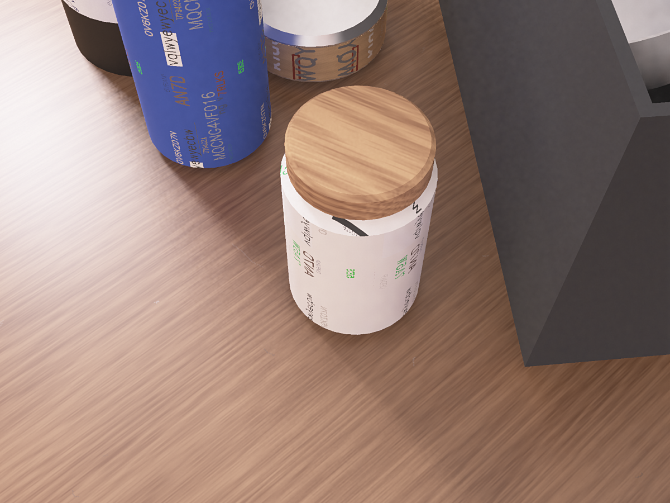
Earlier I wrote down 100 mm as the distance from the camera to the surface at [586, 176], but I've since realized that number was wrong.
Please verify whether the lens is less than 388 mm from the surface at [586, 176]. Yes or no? Yes
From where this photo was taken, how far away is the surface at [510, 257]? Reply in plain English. Estimated at 393 mm.
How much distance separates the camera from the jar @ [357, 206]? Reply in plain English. 304 mm from the camera.
